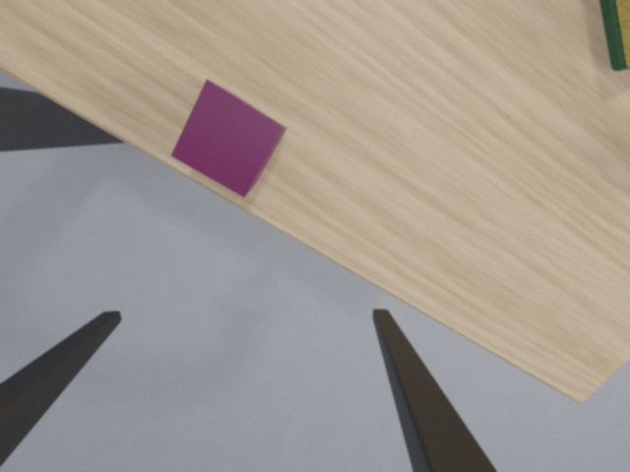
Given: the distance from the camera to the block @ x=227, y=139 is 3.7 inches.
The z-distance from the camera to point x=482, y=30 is 4.3 inches.
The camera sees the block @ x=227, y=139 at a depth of 3.7 inches.
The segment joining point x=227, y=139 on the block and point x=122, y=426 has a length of 42.6 inches.
